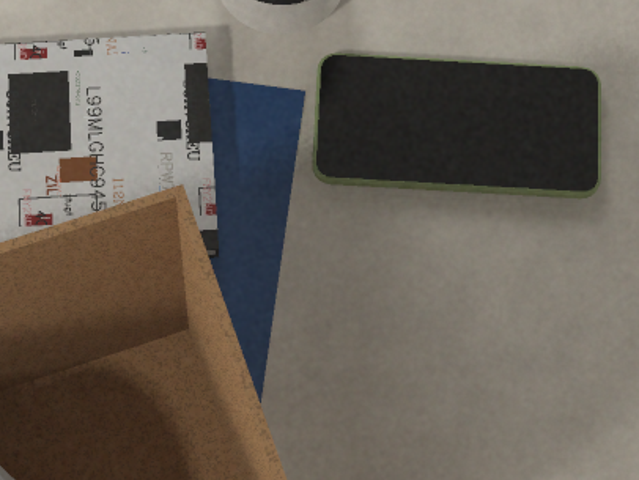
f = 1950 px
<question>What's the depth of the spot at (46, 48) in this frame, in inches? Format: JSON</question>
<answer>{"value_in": 42.5}</answer>
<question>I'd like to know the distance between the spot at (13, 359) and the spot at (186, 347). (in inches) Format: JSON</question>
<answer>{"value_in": 4}</answer>
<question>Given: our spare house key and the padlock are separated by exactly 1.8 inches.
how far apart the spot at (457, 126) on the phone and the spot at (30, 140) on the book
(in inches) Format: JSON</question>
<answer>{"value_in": 9.3}</answer>
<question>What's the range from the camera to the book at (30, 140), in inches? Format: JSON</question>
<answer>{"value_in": 41.8}</answer>
